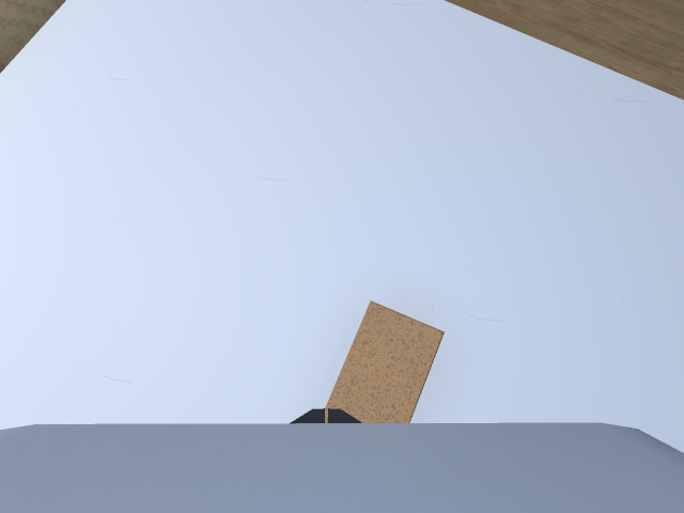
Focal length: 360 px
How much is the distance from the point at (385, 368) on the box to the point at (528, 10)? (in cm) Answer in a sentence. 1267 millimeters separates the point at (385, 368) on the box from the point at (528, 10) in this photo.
It comes to 126.7 cm.

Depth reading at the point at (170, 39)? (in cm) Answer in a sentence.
It's 27.1 cm away.

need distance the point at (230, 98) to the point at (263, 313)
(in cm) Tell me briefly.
15 cm

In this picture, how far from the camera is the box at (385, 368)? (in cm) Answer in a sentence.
The camera is 16.6 cm from the box at (385, 368).

